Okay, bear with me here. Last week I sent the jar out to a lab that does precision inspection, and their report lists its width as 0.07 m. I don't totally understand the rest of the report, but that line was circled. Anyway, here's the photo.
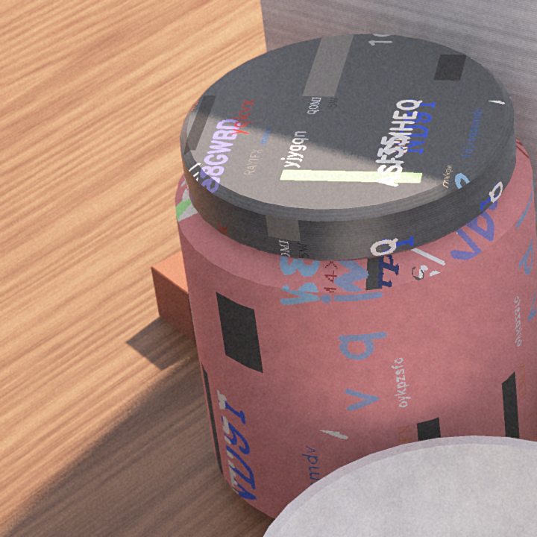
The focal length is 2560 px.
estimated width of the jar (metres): 0.07
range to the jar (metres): 0.48
